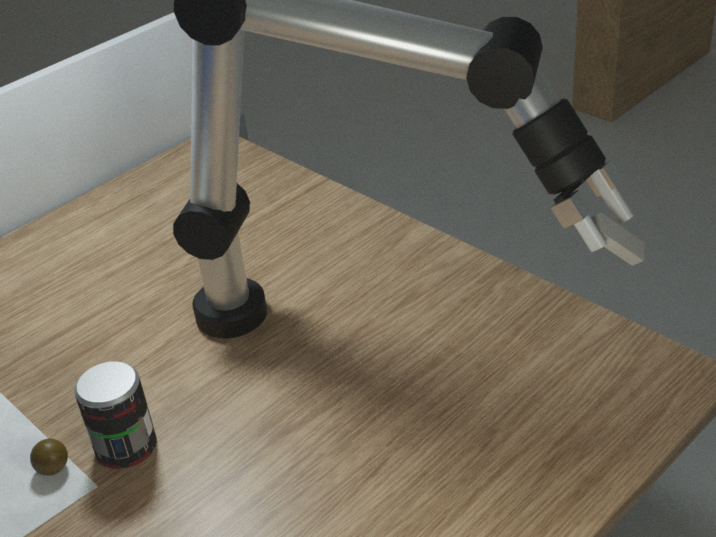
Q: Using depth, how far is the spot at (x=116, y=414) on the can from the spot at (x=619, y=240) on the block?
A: 60.2cm.
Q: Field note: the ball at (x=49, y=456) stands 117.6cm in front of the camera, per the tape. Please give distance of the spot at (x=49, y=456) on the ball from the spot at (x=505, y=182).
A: 192.9cm.
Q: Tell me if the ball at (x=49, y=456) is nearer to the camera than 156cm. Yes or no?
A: Yes.
